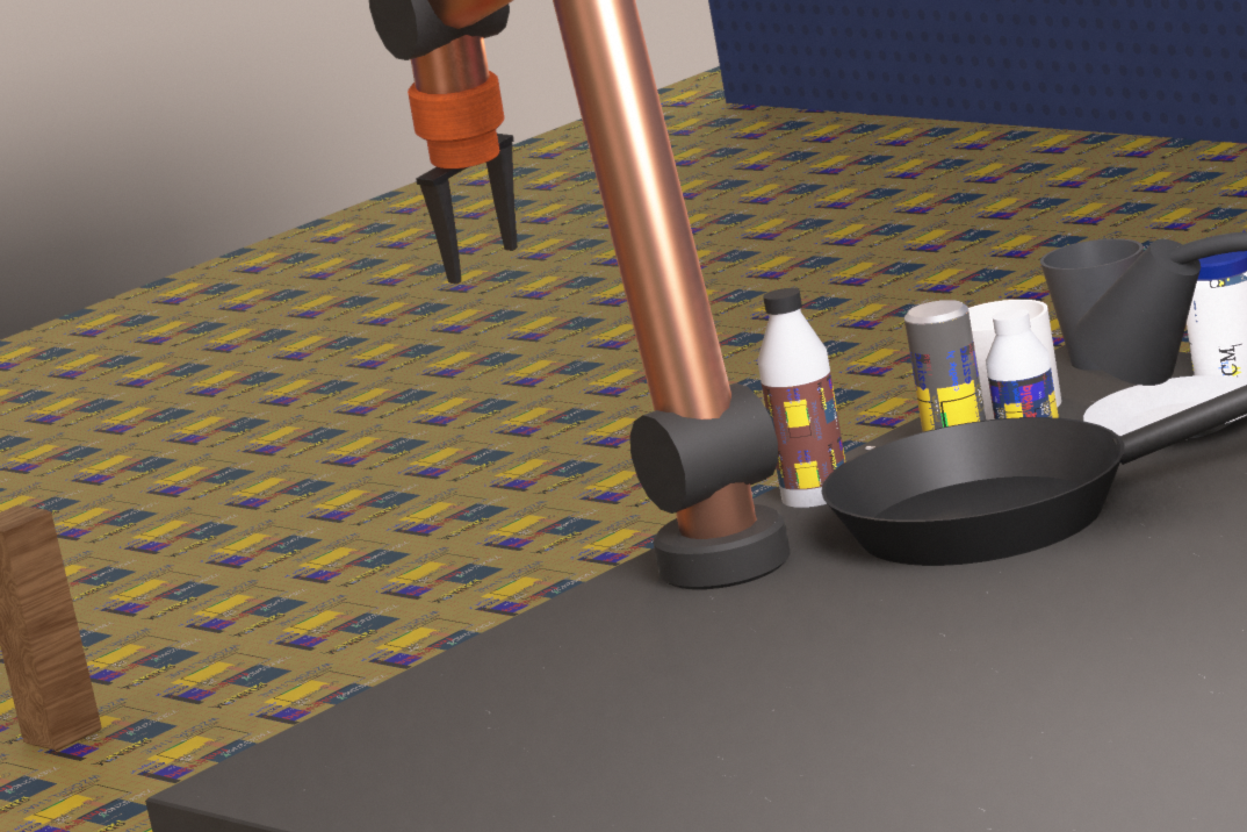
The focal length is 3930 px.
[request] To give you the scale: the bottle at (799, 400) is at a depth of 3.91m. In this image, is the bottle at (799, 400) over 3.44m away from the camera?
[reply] yep
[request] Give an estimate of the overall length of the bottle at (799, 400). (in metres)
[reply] 0.22m
